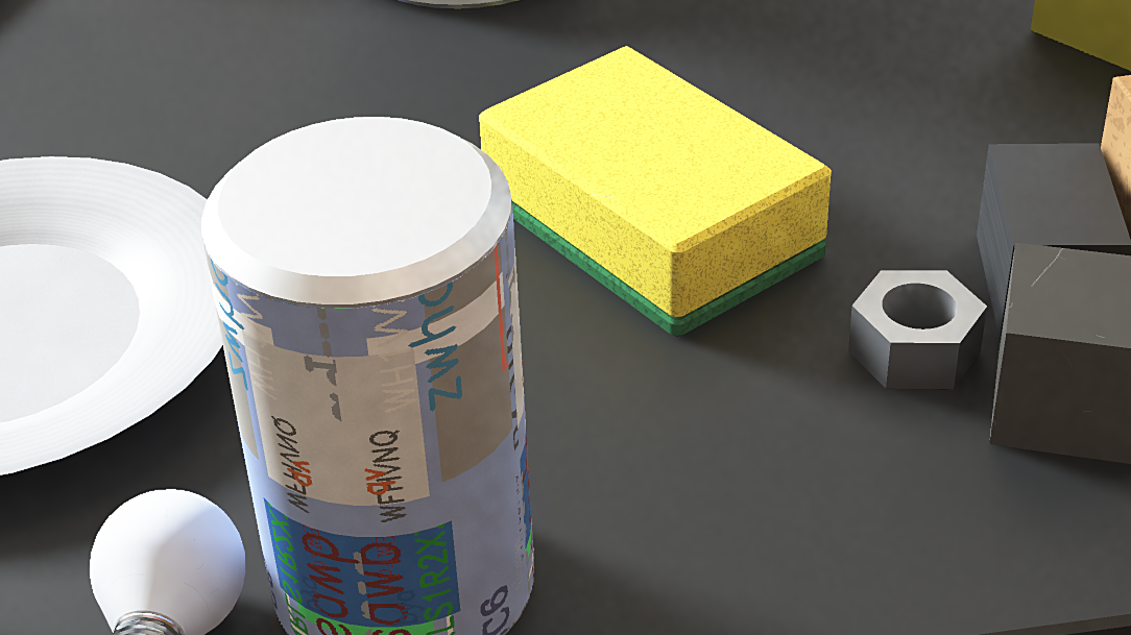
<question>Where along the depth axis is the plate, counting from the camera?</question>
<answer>About 56.1 centimetres.</answer>
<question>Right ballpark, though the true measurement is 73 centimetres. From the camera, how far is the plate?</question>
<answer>73 centimetres.</answer>
